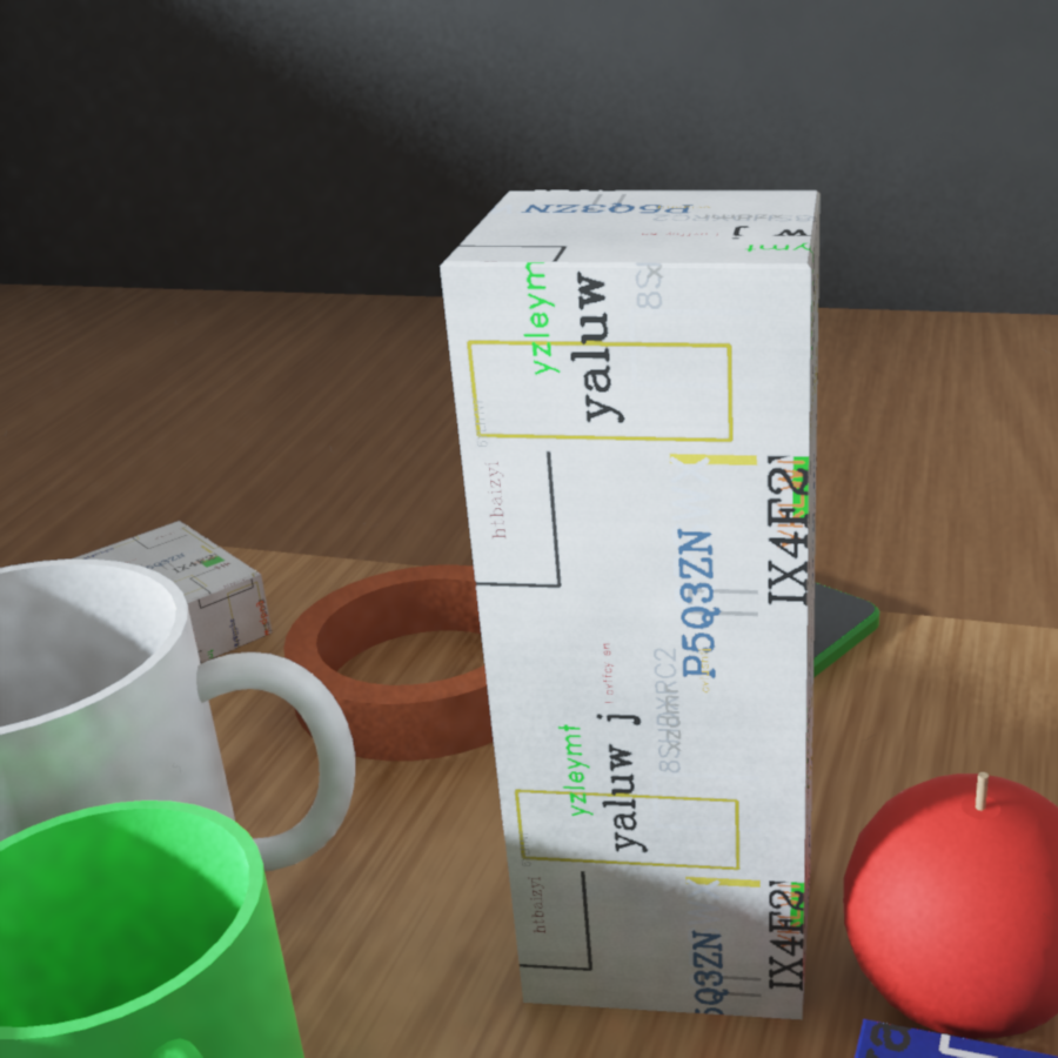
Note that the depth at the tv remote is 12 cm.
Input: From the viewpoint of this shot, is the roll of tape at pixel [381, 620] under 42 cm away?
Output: No
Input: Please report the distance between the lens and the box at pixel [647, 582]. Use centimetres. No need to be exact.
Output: 32 cm
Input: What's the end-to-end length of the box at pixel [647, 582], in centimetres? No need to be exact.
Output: 22 cm
